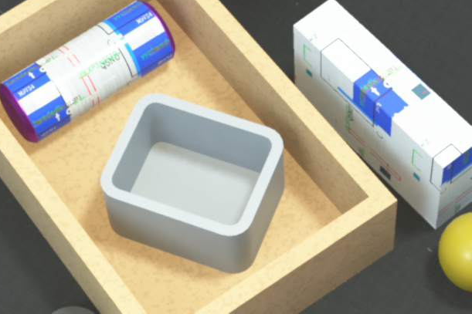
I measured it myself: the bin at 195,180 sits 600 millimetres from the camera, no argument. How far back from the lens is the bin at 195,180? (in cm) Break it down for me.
Depth = 60.0 cm (your figure)
So the depth is 60.0 cm.
